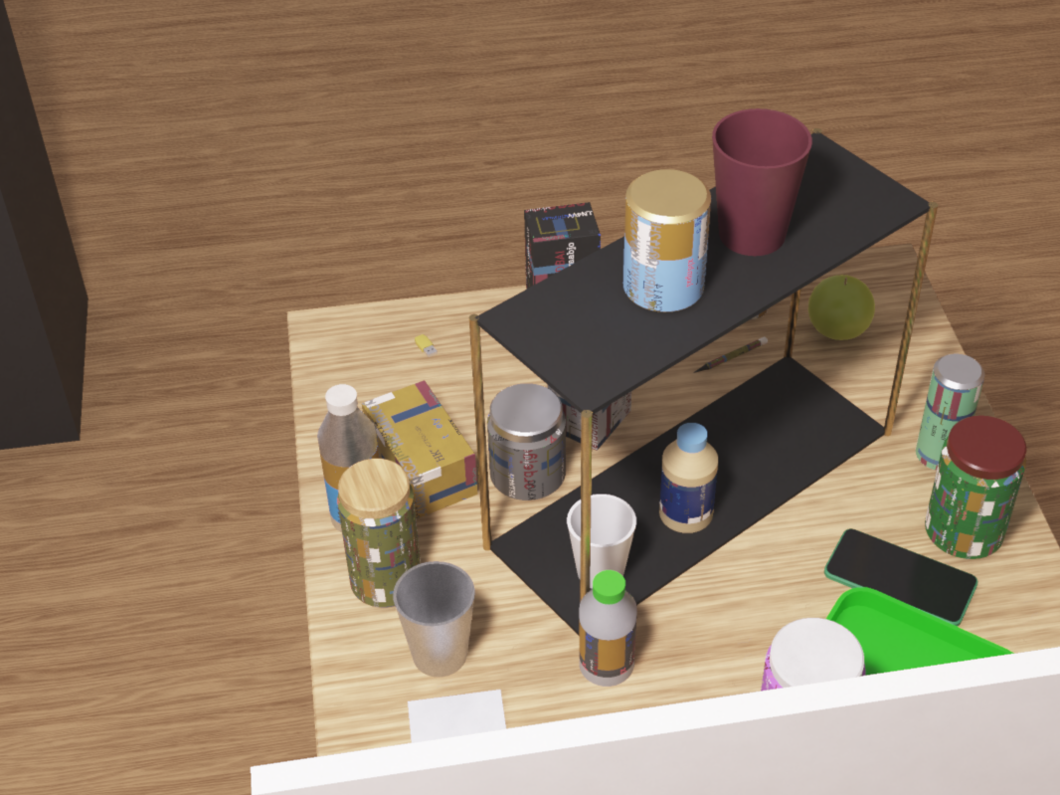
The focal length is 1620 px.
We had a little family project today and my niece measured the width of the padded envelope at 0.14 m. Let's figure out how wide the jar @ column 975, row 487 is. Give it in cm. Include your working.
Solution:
Depth ≈ 161.5 cm
Edge pixels: (936, 475), (1016, 499)
Apparent size = √((1016 − 936)² + (499 − 475)²) = 84 px
Real size = depth × apparent size / focal length = 161.5 × 84 / 1620 = 8.4 cm
